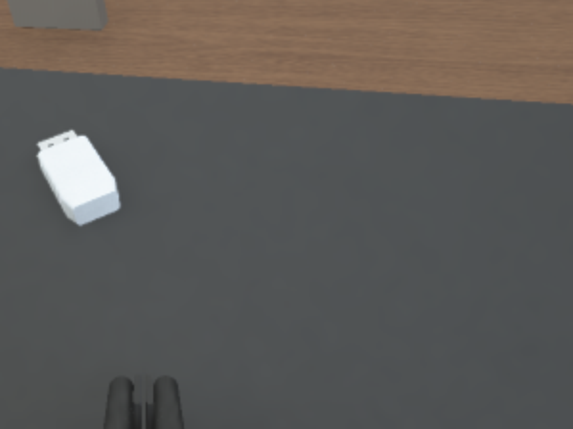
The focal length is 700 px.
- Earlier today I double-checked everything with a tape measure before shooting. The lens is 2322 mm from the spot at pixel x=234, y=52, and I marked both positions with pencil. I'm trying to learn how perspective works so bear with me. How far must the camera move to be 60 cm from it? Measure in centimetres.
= 172.2
